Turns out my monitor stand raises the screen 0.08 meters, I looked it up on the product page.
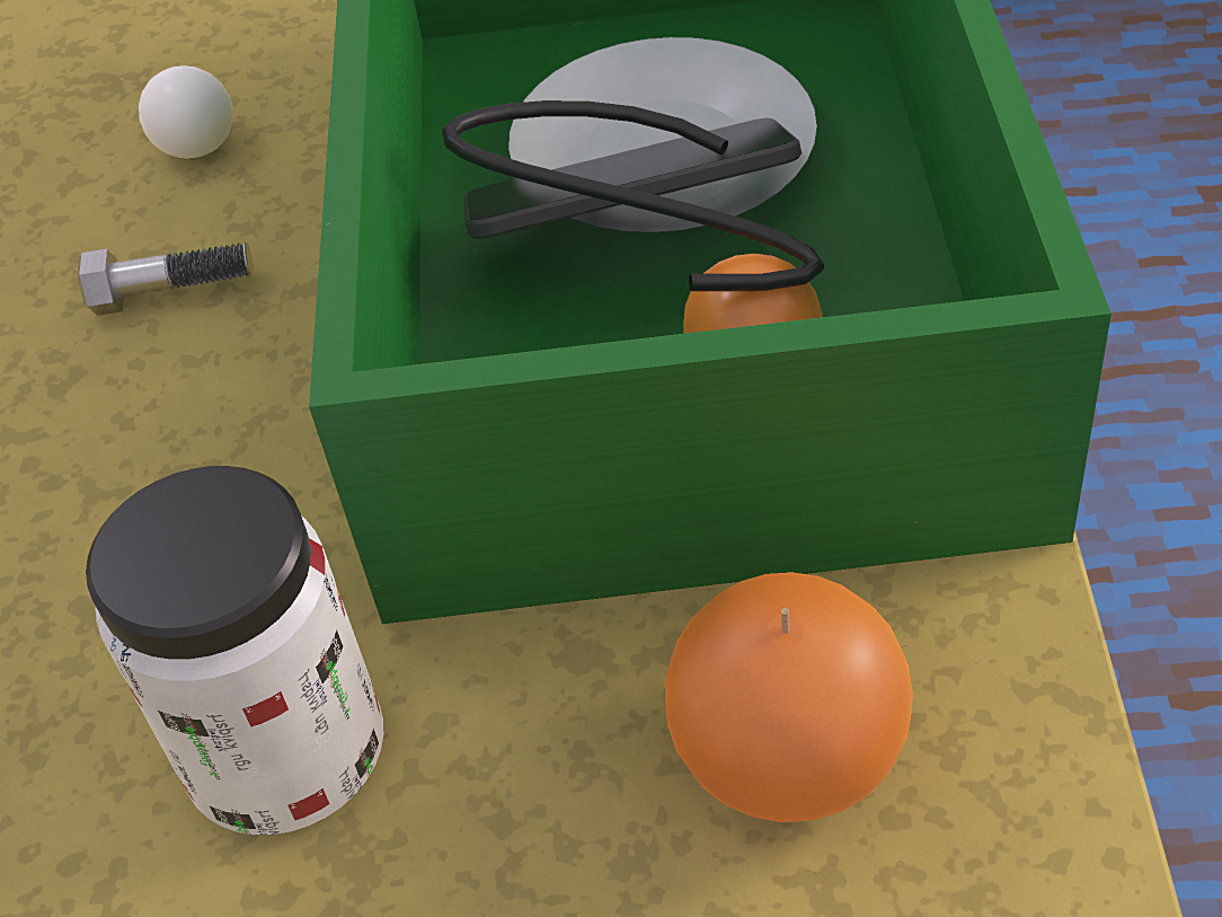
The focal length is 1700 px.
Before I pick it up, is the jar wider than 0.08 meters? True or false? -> False
